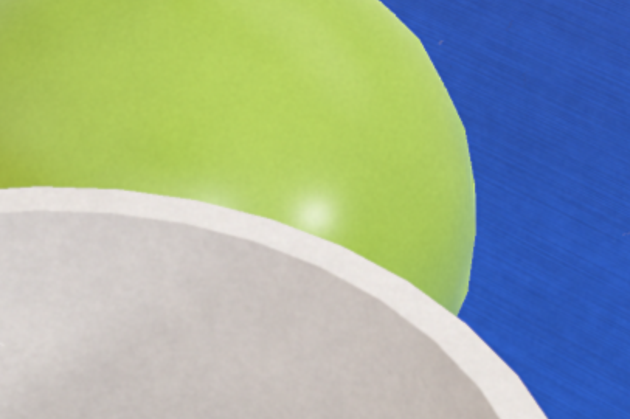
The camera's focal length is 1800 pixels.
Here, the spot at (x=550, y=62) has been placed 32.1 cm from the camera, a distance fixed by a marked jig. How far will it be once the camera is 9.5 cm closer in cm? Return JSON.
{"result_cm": 22.6}
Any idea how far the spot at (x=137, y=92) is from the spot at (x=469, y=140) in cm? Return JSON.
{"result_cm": 11.8}
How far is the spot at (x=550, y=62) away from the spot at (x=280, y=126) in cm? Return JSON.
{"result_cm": 13.9}
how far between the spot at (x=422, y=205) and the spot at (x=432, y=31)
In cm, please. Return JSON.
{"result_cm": 13.1}
